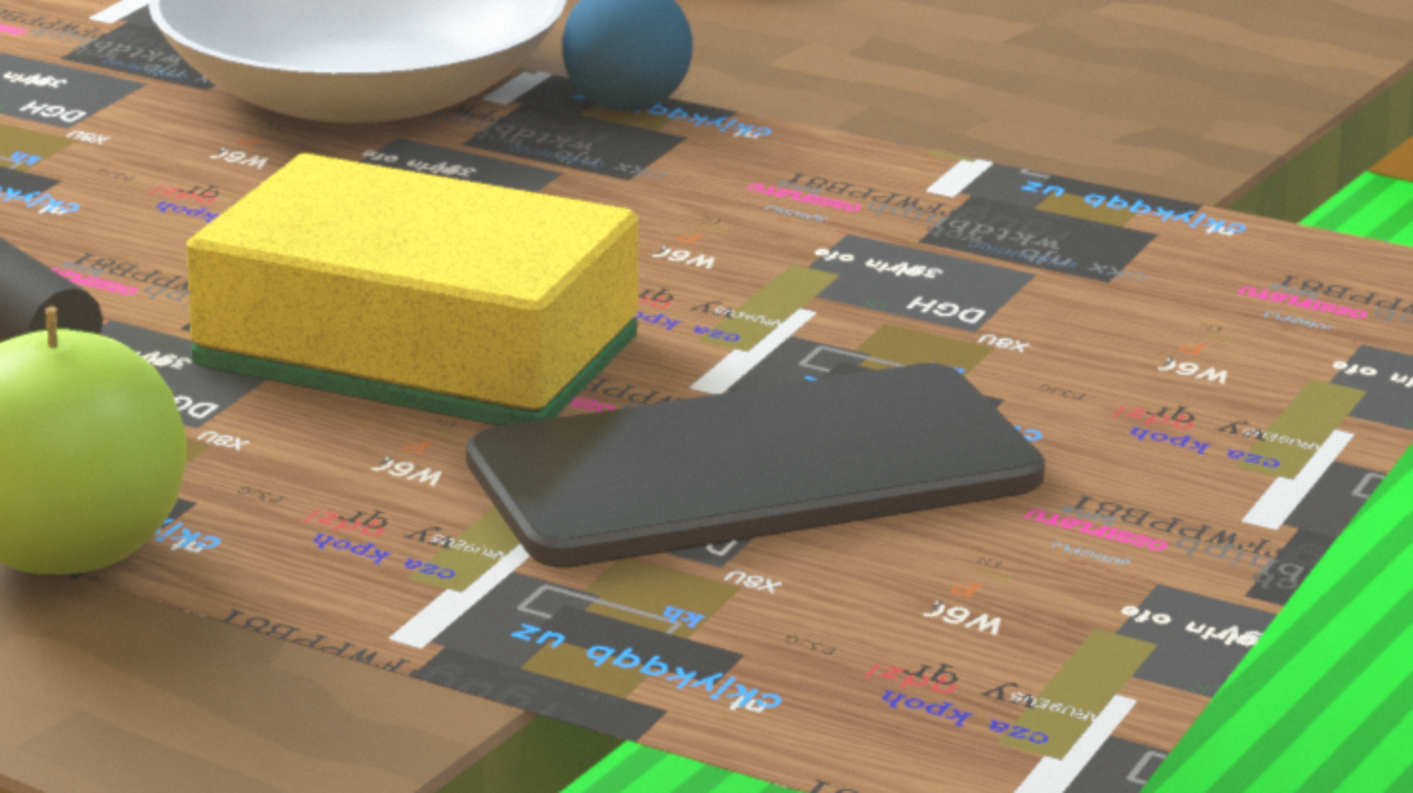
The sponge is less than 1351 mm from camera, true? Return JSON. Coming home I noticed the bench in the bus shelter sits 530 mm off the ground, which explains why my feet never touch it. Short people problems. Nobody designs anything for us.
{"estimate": true}
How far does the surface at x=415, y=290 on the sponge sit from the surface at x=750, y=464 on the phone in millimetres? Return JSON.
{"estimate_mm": 104}
